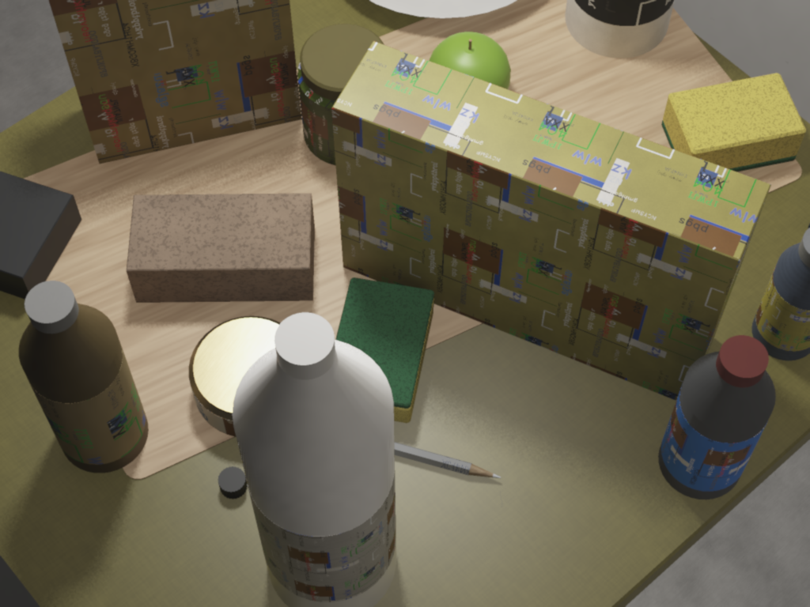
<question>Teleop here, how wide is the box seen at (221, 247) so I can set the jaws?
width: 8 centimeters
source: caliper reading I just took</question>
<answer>8 centimeters</answer>
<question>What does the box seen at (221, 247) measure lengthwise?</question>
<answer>13.6 centimeters</answer>
